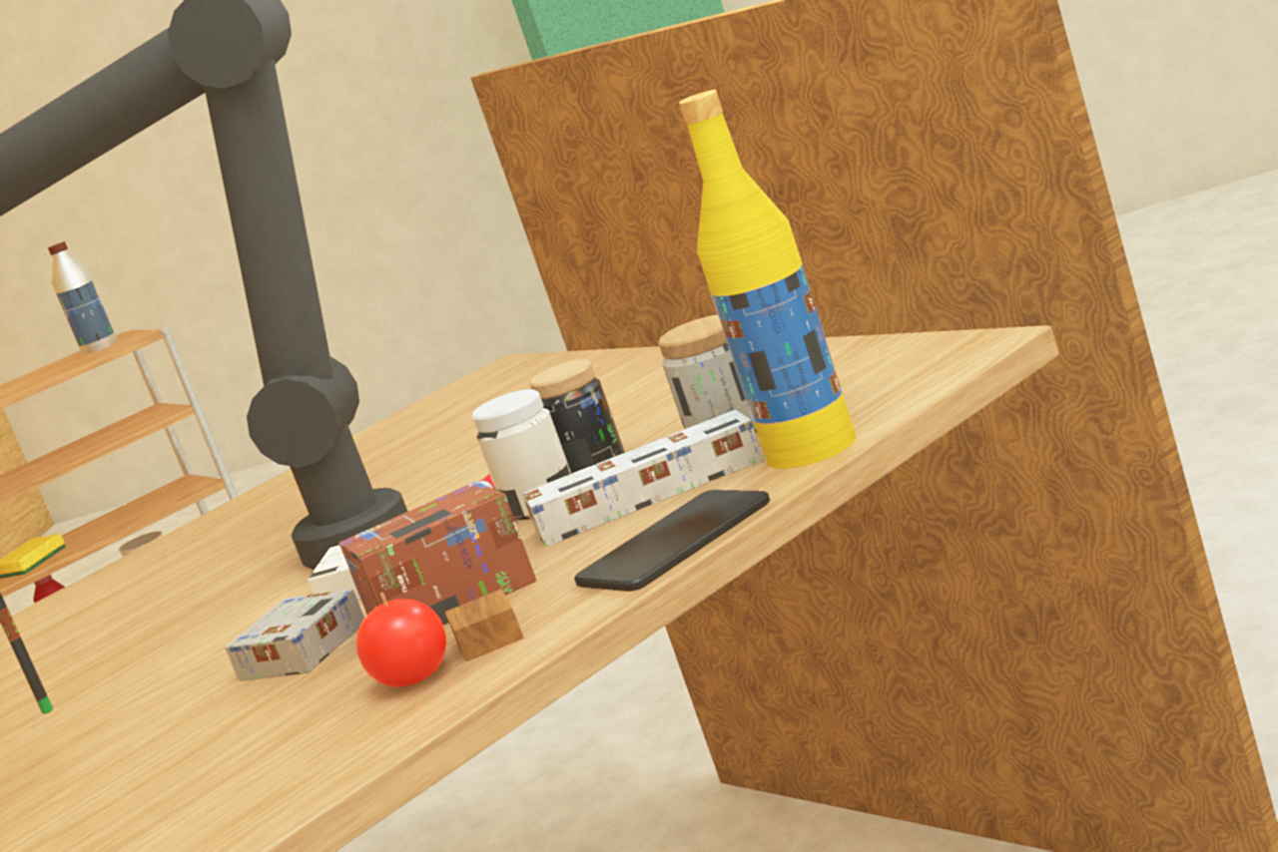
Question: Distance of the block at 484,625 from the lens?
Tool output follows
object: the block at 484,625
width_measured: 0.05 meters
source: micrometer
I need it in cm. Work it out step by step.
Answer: Real size: about 5.0 cm (given)
Edge pixels: (454, 637), (514, 613)
Apparent size = sqrt((514 - 454)^2 + (637 - 613)^2) = 65 px
Focal length: about 1920 px
Depth = focal length * real size / apparent size = 1920 * 5.0 / 65 = 147.7 cm
